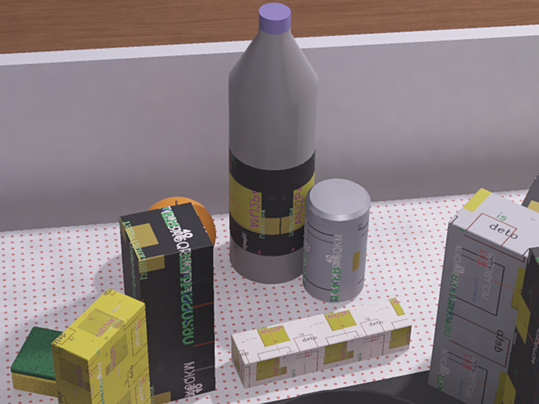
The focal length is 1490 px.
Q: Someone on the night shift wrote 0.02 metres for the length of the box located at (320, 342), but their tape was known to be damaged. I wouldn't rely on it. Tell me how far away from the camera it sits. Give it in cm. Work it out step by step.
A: Real size ≈ 18.2 cm
Endpoints: (233, 363), (408, 320)
Size in the image = √((408 − 233)² + (363 − 320)²) = 180 px
Depth = focal length × real size / size in the image = 1490 × 18.2 / 180 = 150.7 cm
